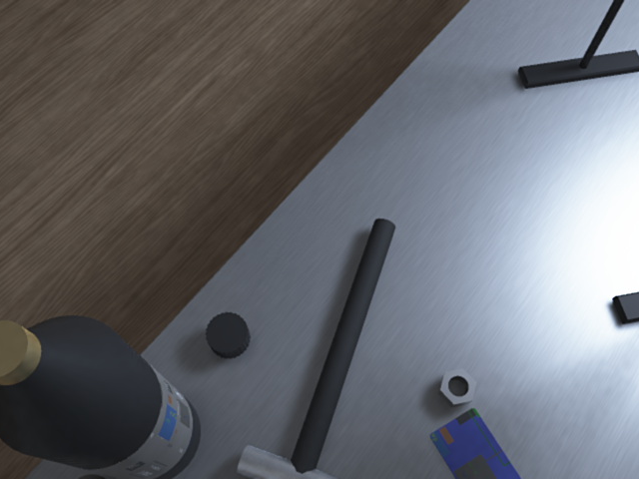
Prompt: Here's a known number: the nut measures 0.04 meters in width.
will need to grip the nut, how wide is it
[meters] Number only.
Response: 0.04

